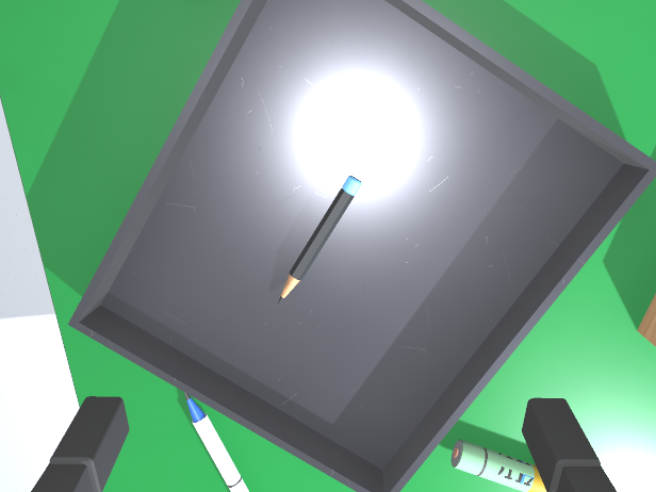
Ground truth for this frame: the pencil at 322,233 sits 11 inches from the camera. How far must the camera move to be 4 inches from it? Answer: That would be 7 inches.
